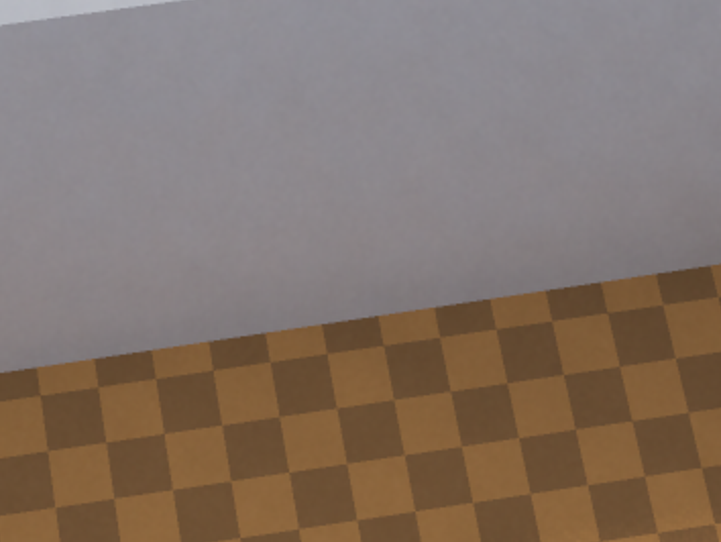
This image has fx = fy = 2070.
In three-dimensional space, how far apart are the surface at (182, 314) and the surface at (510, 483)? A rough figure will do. 6 cm
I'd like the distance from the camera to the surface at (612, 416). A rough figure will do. 35 cm
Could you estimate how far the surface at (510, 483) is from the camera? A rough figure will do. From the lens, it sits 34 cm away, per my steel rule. 34 cm
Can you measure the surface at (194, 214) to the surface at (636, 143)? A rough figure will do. 6 cm
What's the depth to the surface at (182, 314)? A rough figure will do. 33 cm
